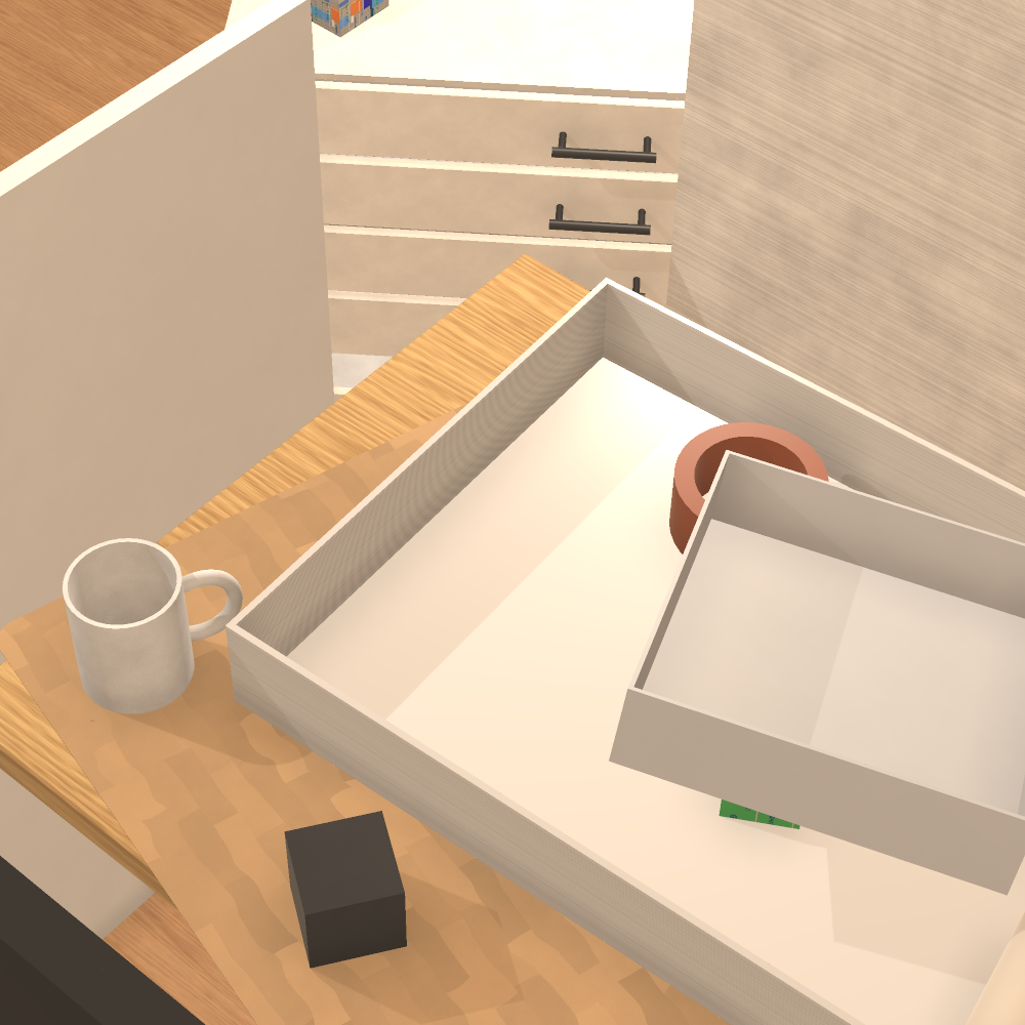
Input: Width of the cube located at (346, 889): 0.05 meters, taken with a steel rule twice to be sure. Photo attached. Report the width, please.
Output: 0.05 meters
